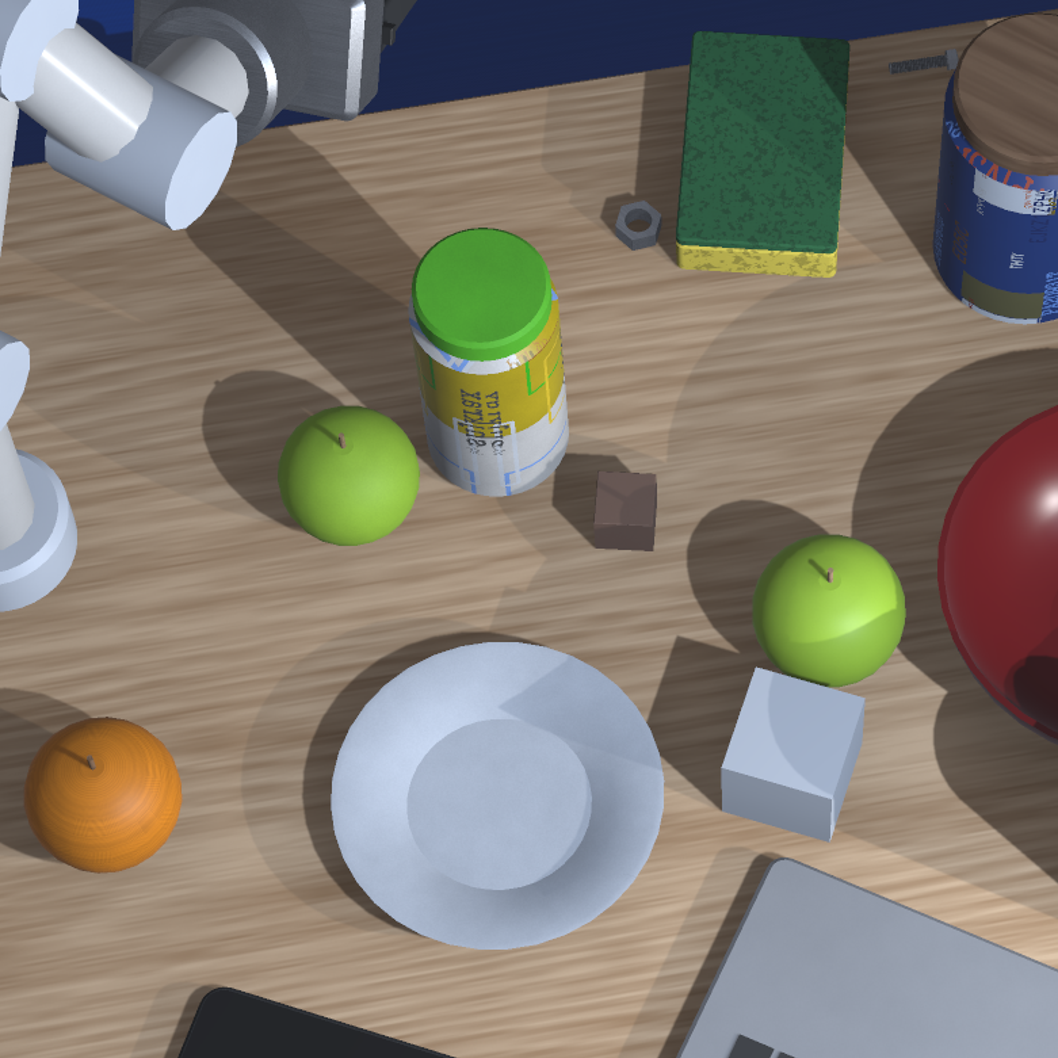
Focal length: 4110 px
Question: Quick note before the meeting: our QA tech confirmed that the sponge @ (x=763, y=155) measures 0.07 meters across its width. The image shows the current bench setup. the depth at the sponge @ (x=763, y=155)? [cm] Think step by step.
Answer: Real size = 7.0 cm, as given
Endpoints: (684, 149), (843, 159)
Apparent size = √((843 - 684)² + (159 - 149)²) = 159 px
Distance from the camera = focal length · real size / apparent size = 4110 · 7.0 / 159 = 180.9 cm
